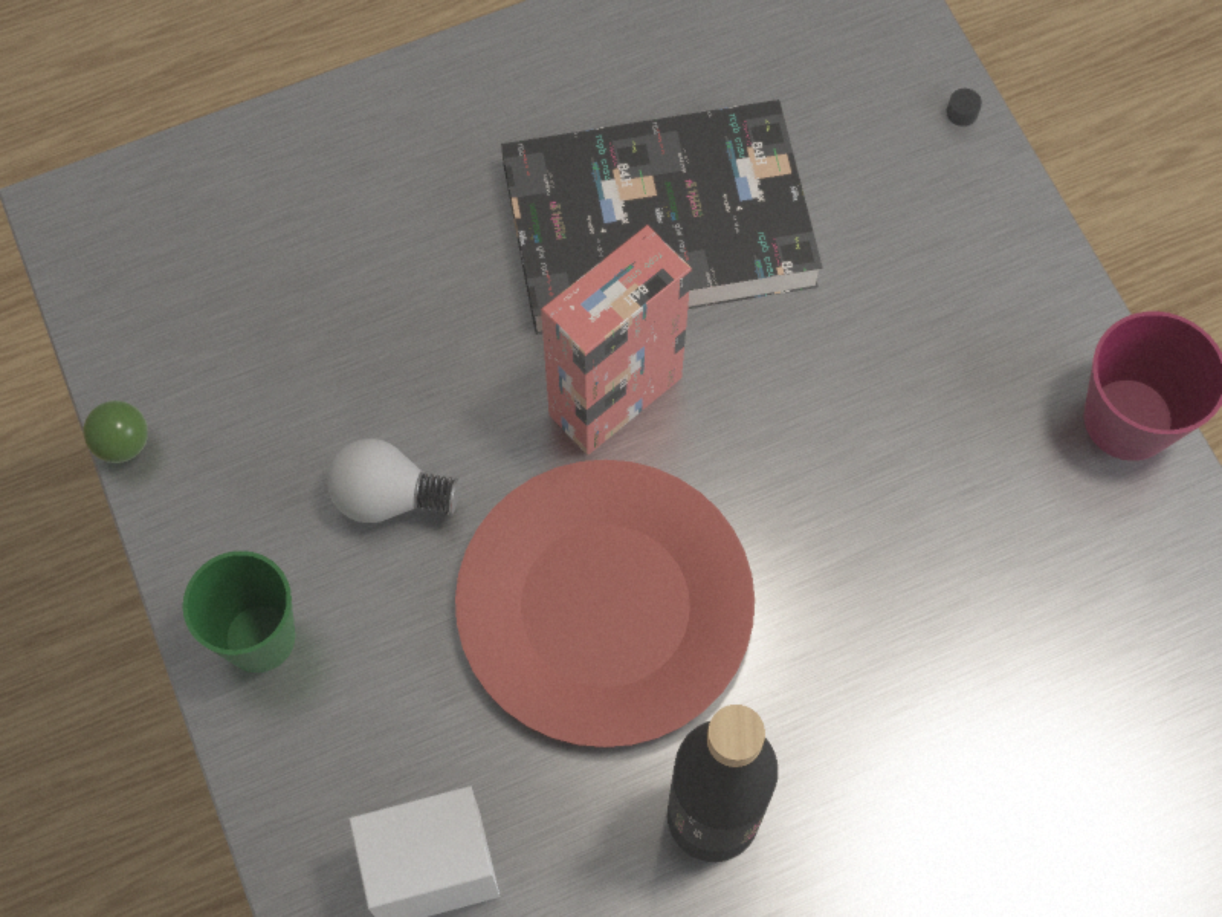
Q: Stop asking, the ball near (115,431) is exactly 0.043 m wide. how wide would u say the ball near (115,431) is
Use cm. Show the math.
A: Real size ≈ 4.3 cm (from the question)
No estimate is needed, so the answer is 4.3 cm.
